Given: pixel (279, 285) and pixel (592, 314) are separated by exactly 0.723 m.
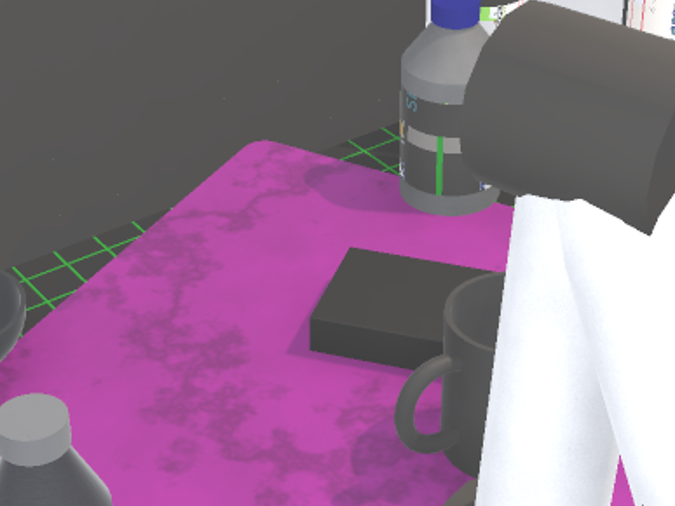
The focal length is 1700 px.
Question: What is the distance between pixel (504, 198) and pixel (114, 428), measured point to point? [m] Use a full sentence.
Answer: Between pixel (504, 198) and pixel (114, 428), the distance is 0.426 m.

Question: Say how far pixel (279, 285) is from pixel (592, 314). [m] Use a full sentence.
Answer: As the crow flies, pixel (279, 285) to pixel (592, 314) is 0.723 m.

